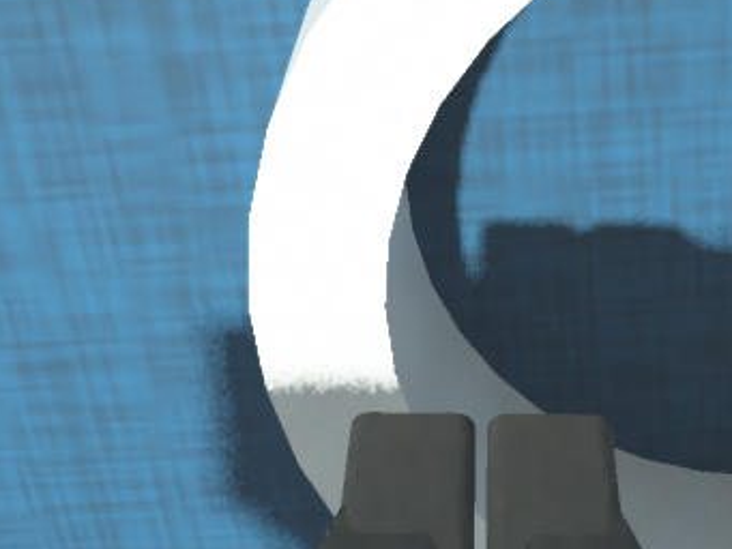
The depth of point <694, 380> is 15.6 cm.
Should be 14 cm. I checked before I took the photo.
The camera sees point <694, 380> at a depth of 14 cm.
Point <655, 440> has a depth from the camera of 14.4 cm.
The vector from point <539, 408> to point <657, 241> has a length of 2.2 cm.
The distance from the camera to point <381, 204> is 10.8 cm.
